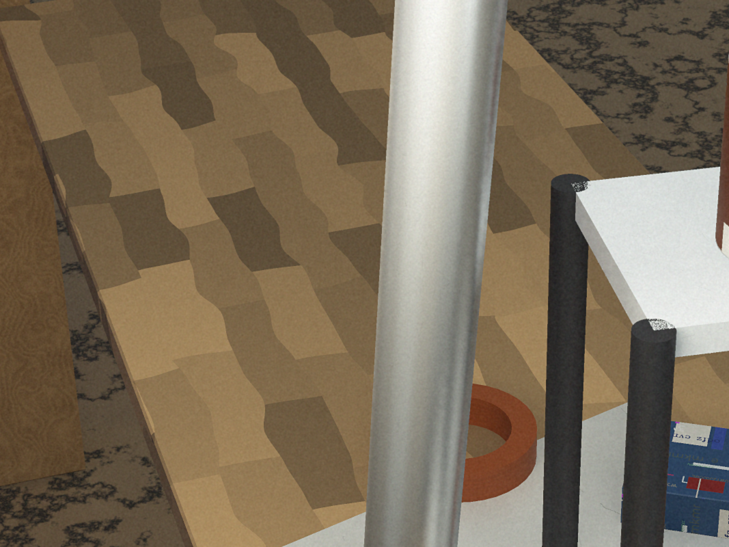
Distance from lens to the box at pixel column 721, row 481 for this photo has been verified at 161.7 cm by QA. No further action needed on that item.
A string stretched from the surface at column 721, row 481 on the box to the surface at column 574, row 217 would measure 38.6 cm.
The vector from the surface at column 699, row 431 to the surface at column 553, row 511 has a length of 27.1 cm.
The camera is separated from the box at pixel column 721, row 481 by 161.7 cm.
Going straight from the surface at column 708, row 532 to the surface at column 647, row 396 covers 47 cm.
